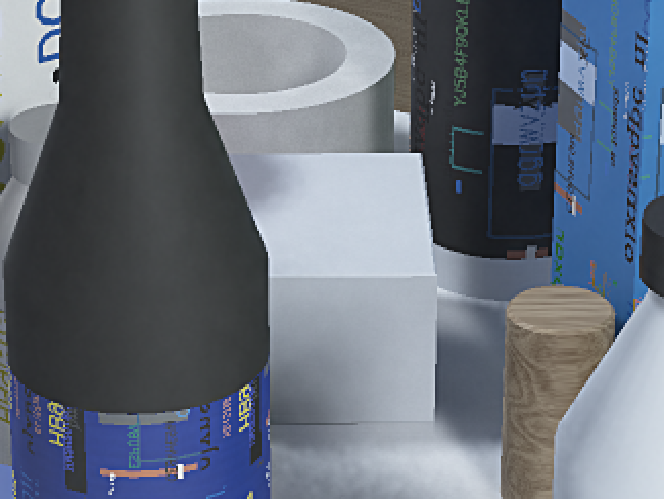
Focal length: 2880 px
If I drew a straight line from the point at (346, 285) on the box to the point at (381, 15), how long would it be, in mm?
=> 2470 millimeters.
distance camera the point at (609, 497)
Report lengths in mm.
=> 590 millimeters.
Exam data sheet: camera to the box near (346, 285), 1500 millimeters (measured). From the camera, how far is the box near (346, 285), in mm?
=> 1500 millimeters.
